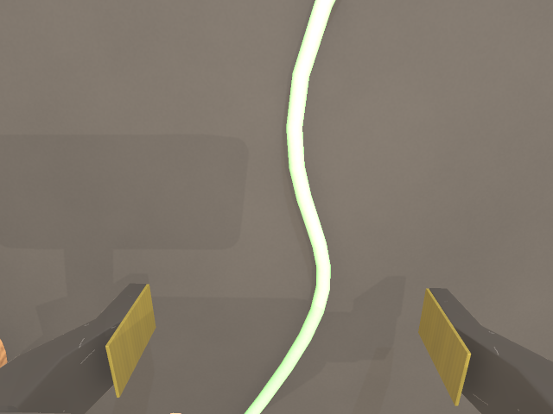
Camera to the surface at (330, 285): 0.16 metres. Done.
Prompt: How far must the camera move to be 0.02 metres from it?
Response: Going by the figure you gave, it's 0.14 metres.

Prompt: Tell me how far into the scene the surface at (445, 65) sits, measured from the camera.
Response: The depth at the surface at (445, 65) is 0.128 metres.

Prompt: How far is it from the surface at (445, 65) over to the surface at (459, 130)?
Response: In the real scene, the surface at (445, 65) and the surface at (459, 130) are separated by 0.025 metres, point to point.

